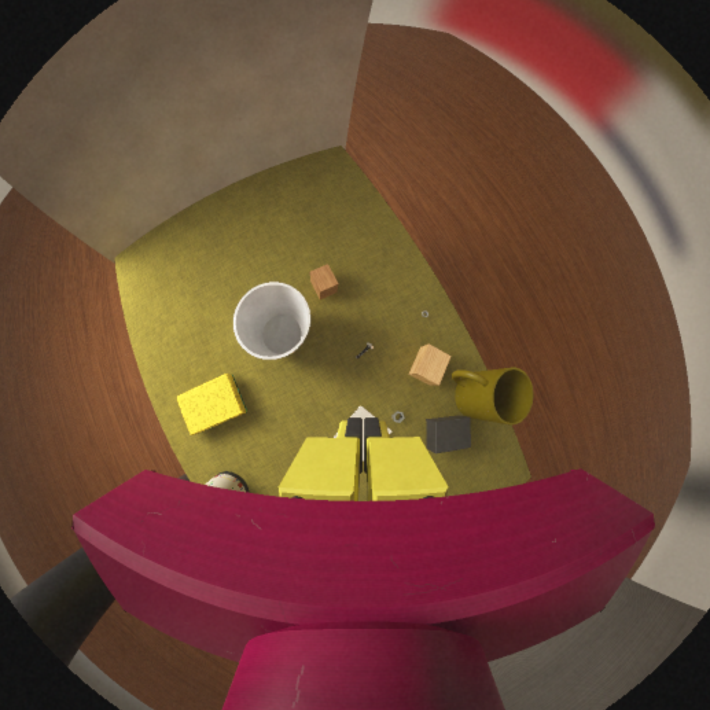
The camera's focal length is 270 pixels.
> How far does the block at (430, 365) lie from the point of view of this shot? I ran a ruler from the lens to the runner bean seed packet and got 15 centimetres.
37.2 centimetres
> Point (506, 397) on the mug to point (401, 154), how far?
159.4 centimetres
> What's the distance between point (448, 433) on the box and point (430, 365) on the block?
10.3 centimetres
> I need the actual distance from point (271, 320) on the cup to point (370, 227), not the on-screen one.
22.9 centimetres
